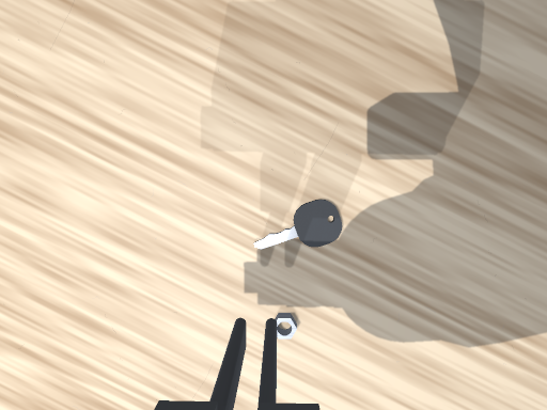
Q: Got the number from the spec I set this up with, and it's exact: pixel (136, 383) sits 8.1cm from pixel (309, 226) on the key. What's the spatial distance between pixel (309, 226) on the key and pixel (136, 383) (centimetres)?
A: 8.1
